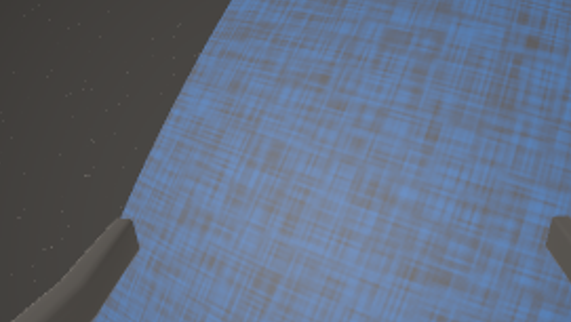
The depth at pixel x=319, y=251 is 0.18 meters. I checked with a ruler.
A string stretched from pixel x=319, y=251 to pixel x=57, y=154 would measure 1.032 meters.
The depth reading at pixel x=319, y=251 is 0.18 meters.
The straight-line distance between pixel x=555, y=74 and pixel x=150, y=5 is 1.095 meters.
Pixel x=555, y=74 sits 0.166 meters from the camera.
